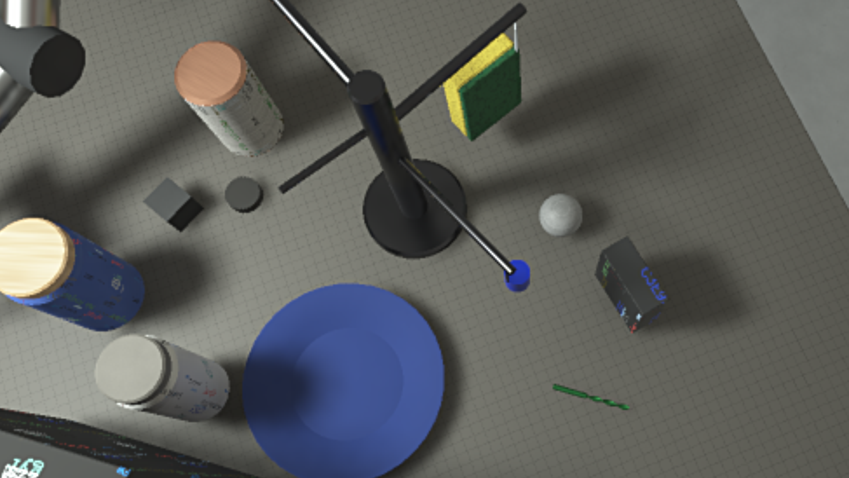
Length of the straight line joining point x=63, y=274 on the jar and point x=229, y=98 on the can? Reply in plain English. The direct distance between point x=63, y=274 on the jar and point x=229, y=98 on the can works out to 205 mm.
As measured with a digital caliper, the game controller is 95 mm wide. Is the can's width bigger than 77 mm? no
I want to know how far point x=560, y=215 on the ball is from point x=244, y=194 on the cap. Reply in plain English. Straight-line distance, point x=560, y=215 on the ball to point x=244, y=194 on the cap: 321 mm.
